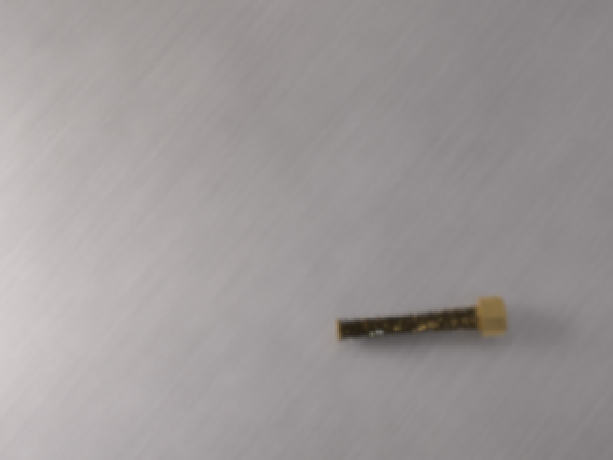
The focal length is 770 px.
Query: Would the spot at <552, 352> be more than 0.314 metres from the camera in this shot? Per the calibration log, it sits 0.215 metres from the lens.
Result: No.
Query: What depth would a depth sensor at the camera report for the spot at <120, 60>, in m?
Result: 0.254 metres.
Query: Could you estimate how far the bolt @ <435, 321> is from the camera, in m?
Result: 0.213 metres.
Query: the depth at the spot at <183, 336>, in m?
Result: 0.227 metres.
